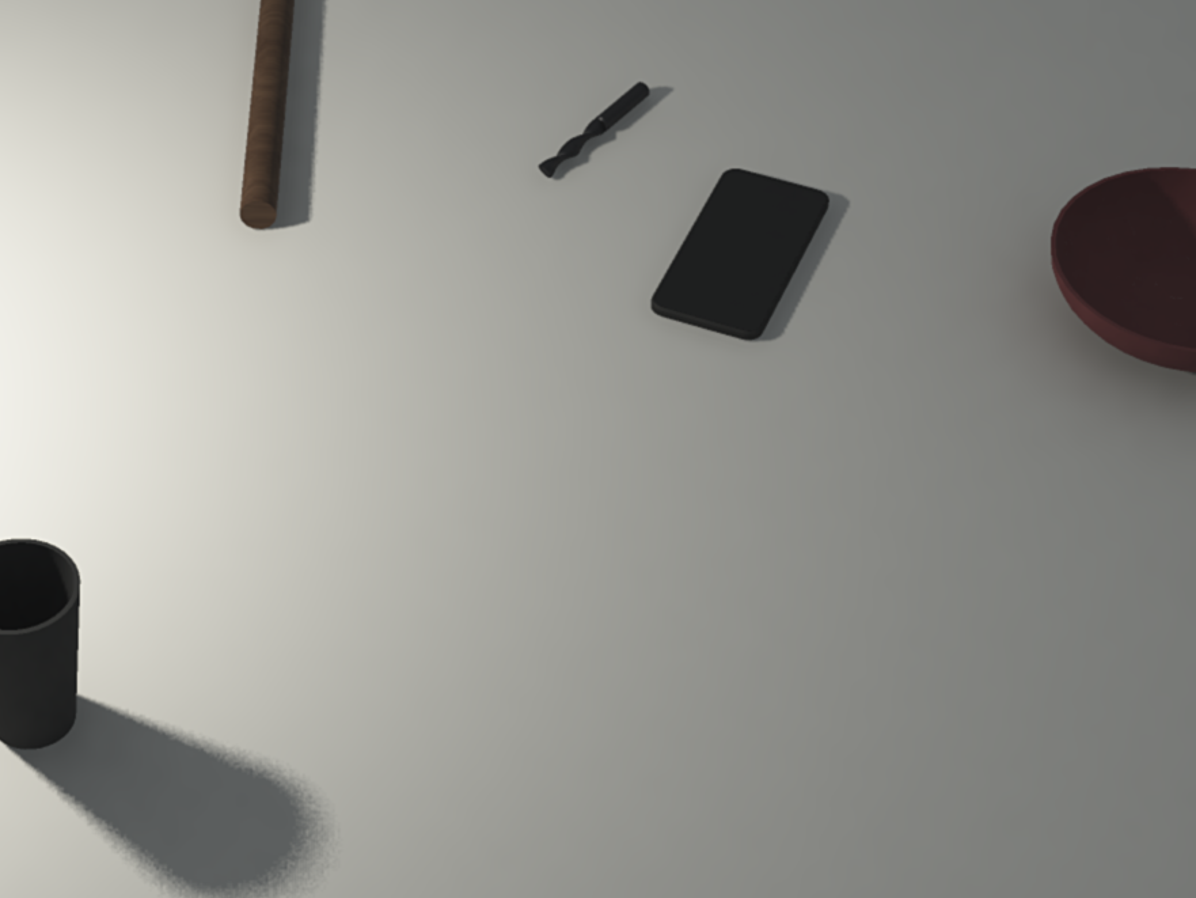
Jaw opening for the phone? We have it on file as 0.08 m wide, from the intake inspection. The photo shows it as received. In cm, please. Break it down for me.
Physical span = 8.0 cm (from the question)
So the width is 8.0 cm.
